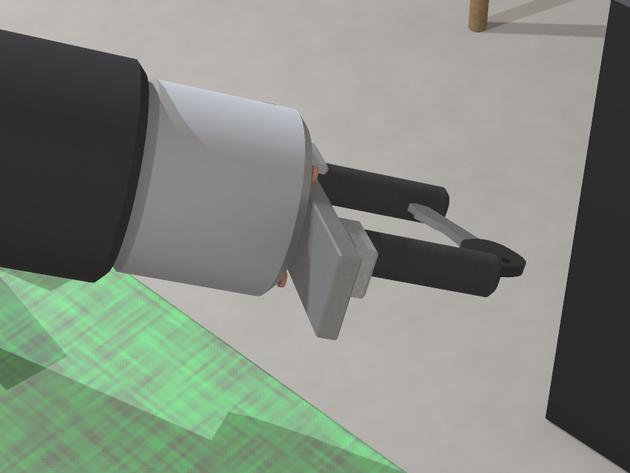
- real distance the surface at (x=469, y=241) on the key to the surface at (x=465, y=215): 1.452 m
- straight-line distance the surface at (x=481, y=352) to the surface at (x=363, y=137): 0.42 m
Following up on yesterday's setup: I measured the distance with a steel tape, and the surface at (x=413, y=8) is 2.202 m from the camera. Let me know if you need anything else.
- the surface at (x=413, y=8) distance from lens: 2.202 m
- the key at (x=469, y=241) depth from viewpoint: 0.424 m
